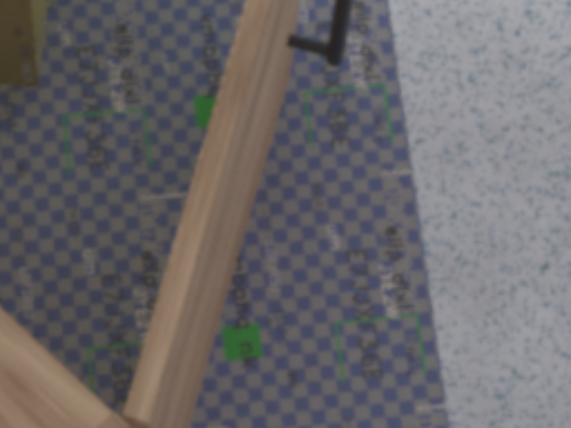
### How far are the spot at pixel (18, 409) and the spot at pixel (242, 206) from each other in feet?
Roughly 1.1ft

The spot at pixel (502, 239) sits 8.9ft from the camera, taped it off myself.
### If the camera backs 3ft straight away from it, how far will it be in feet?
11.9ft

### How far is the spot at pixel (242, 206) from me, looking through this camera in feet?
Roughly 6.1ft

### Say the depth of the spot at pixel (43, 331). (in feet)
Roughly 6.4ft

